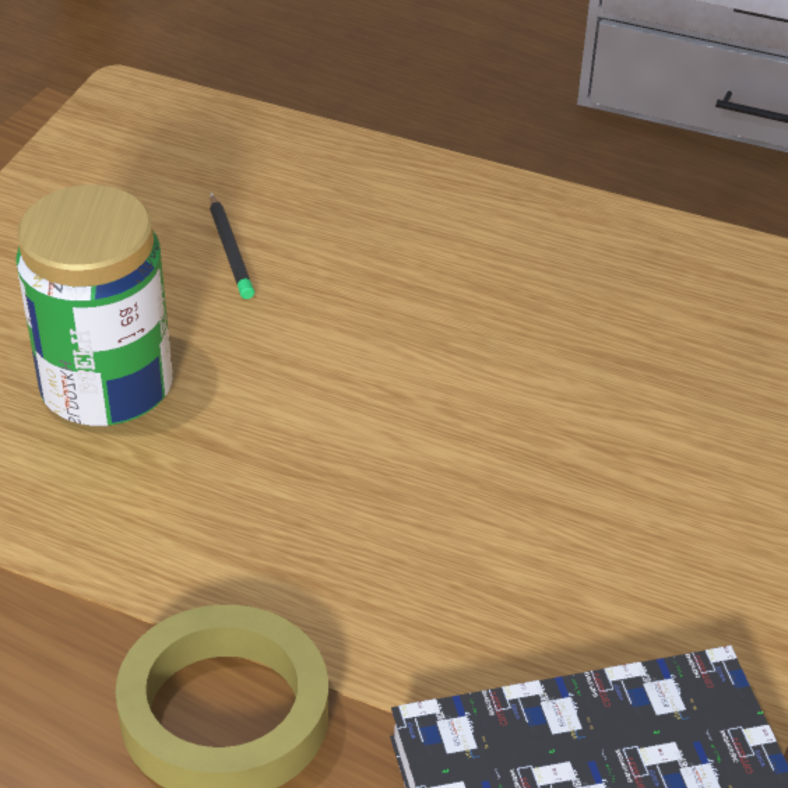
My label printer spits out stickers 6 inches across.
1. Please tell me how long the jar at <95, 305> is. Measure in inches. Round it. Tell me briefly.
close to 5 inches
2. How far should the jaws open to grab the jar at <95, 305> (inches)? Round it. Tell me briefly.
Approximately 3 inches.
